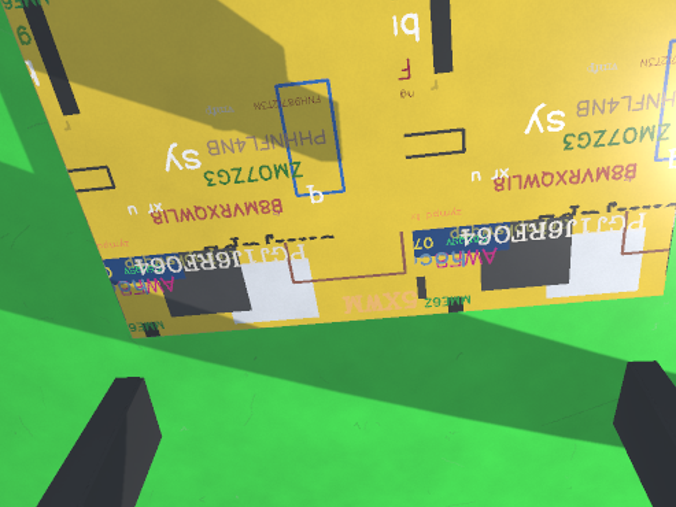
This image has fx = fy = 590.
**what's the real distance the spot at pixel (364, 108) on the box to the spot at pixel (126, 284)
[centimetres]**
12.1 cm.

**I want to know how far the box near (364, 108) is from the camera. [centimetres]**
20 cm.

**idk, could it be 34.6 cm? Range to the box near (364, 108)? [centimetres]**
20 cm.

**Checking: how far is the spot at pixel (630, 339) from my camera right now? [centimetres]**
32.1 cm.

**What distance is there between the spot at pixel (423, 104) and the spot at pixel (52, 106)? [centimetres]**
12.8 cm.

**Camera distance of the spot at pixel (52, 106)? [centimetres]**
20.8 cm.

